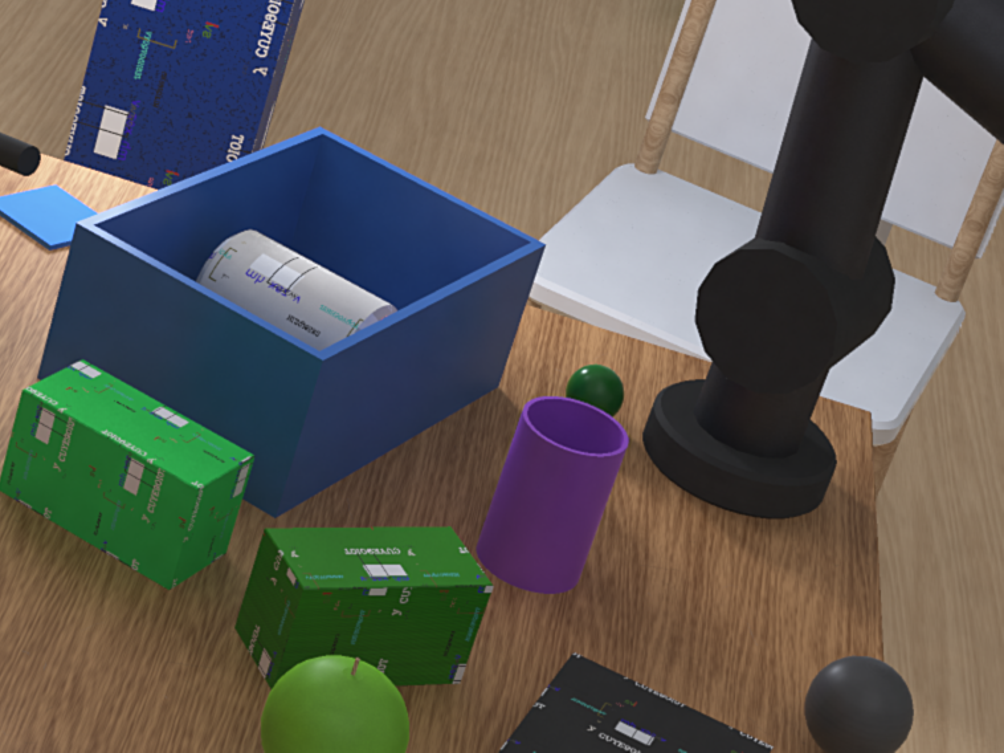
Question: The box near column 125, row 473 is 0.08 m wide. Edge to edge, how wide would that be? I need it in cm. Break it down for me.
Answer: Actual span ≈ 8.0 cm (given)
So the width is 8.0 cm.
